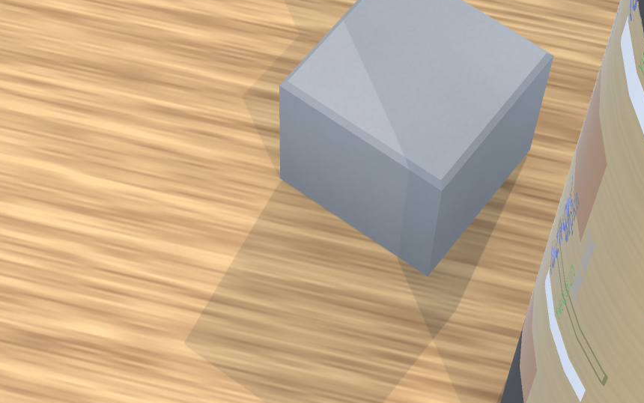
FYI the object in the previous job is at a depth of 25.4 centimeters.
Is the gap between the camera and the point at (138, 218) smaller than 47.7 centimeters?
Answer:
yes
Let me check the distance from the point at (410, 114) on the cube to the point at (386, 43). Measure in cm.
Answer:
1.8 centimeters
